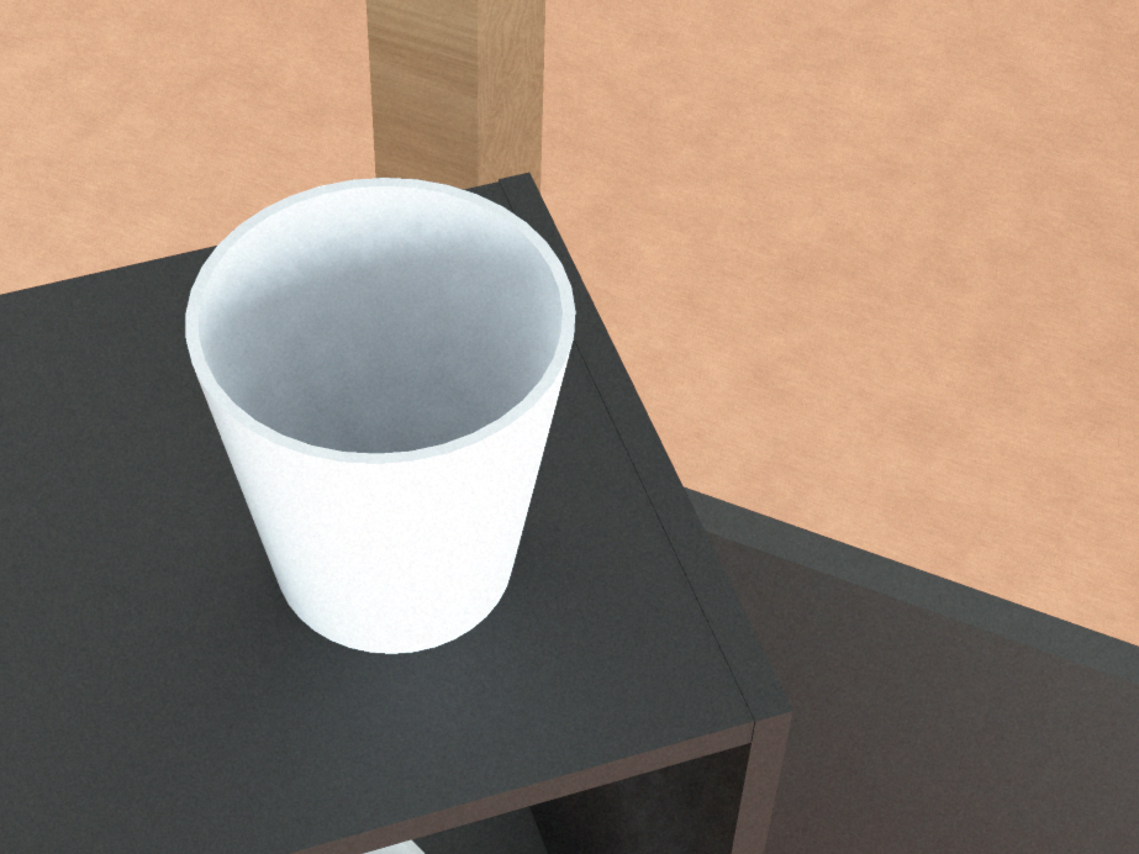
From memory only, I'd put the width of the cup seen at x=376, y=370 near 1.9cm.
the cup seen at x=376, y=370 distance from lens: 56.8cm
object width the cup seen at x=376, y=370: 8.5cm
